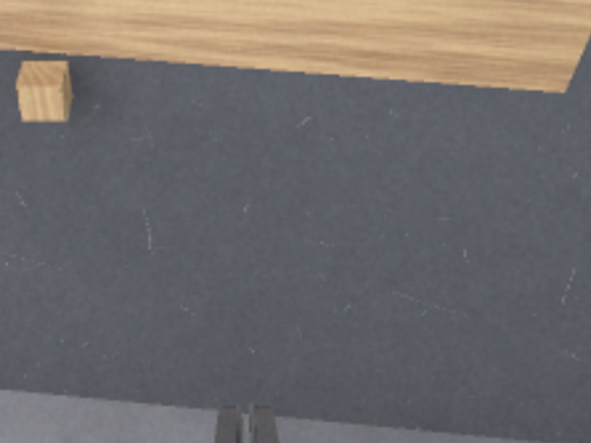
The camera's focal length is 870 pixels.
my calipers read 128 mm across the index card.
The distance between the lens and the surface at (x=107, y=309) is 601 mm.
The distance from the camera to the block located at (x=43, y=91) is 433 mm.
